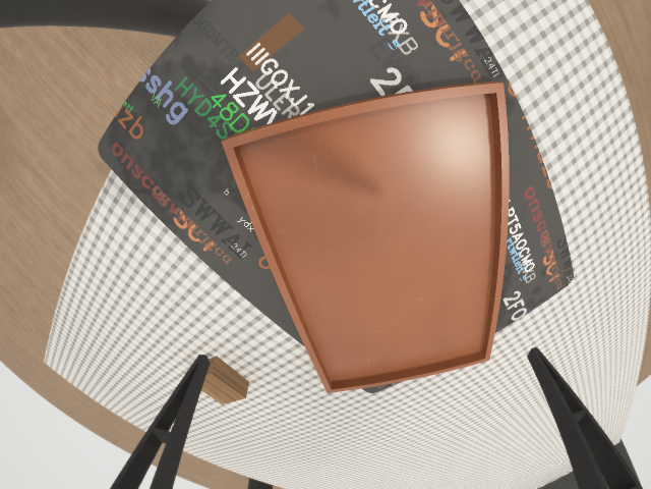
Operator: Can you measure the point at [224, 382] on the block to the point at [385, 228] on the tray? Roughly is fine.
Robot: ~19 cm.
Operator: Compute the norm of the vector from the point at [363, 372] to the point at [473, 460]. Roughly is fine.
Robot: ~40 cm.
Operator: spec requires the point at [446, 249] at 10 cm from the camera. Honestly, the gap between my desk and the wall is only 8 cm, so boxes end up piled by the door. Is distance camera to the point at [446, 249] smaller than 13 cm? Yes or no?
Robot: No.
